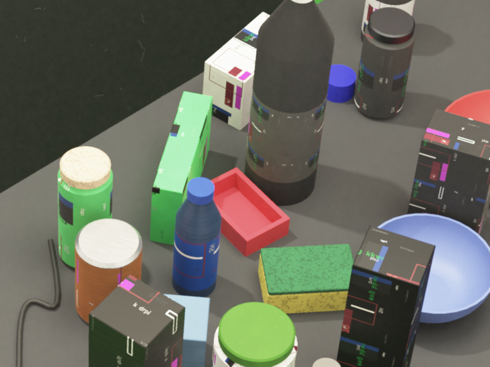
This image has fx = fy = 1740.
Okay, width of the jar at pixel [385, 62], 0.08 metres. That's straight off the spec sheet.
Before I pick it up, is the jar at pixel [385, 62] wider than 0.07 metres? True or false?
True.
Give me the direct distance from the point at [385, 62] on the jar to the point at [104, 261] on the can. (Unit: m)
Approximately 0.63 metres.
